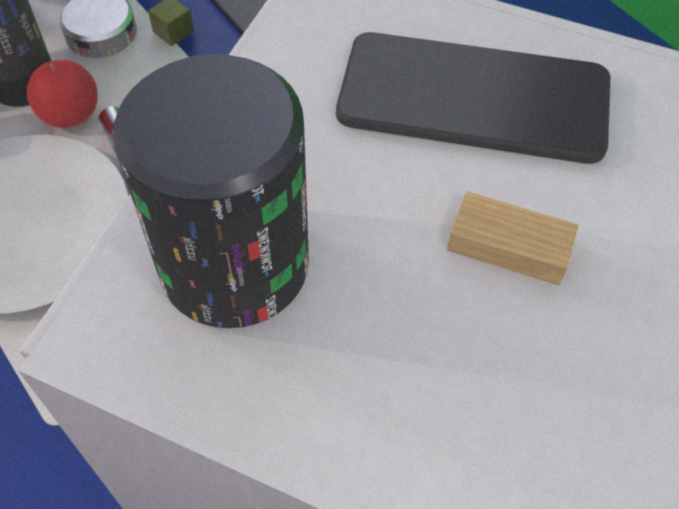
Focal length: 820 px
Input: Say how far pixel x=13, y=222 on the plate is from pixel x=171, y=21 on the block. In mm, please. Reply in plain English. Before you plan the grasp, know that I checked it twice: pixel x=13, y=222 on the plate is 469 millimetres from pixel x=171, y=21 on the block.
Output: The distance from pixel x=13, y=222 on the plate to pixel x=171, y=21 on the block is 469 millimetres.
